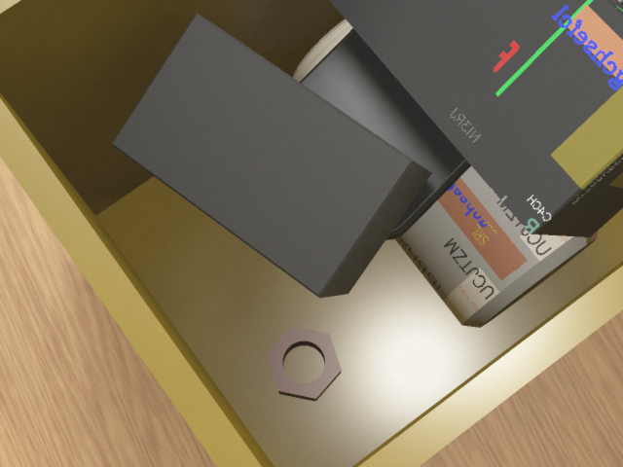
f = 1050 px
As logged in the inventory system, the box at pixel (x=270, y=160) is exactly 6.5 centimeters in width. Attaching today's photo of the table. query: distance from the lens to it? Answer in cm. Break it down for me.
True size ~ 6.5 cm (your figure)
Opposite edges: (223, 226), (314, 92)
Size in the image = sqrt((314 - 223)**2 + (226 - 92)**2) = 162 px
Distance from the camera = focal length * true size / size in the image = 1050 * 6.5 / 162 = 42.1 cm
